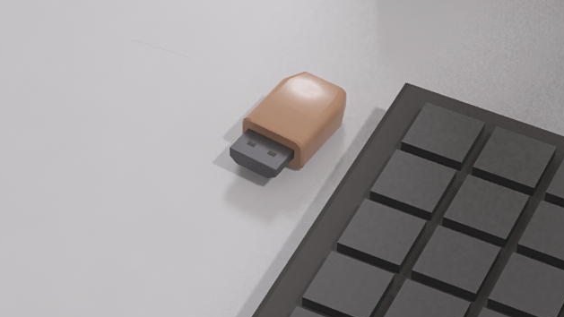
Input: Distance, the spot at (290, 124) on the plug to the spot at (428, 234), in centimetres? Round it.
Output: 5 centimetres
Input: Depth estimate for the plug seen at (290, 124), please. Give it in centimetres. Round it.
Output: 48 centimetres
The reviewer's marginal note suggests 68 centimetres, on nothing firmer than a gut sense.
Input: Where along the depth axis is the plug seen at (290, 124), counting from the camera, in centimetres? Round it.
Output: 48 centimetres
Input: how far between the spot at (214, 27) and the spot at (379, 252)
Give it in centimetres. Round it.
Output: 11 centimetres
